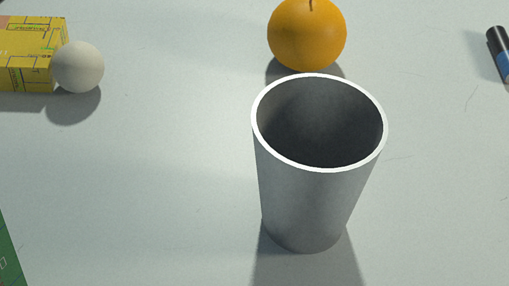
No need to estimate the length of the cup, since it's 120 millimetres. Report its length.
120 millimetres.
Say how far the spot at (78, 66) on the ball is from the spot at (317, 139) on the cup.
205 millimetres.
